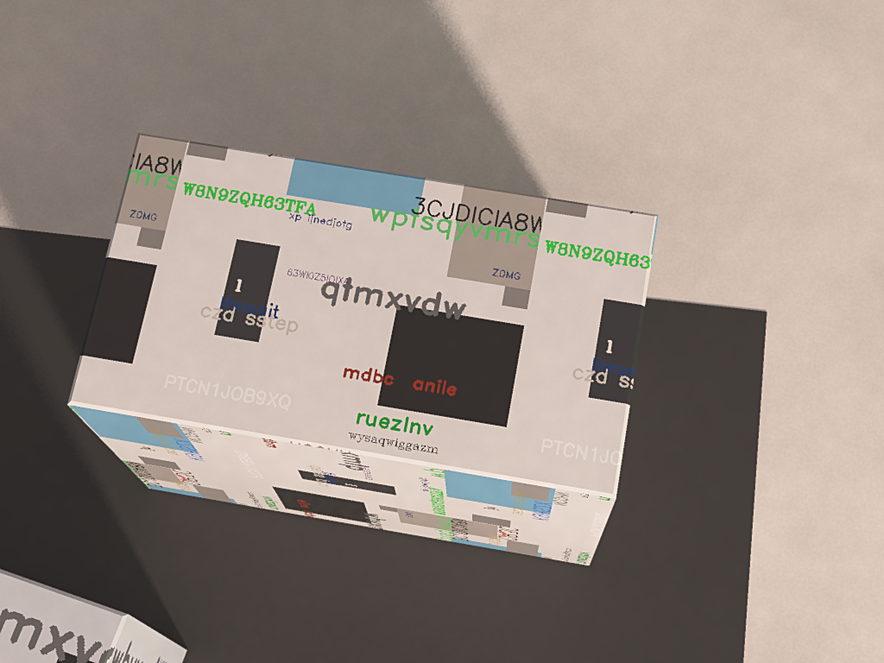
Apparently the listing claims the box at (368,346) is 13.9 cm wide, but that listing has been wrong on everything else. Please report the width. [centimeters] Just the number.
12
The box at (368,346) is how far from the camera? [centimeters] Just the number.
34.4
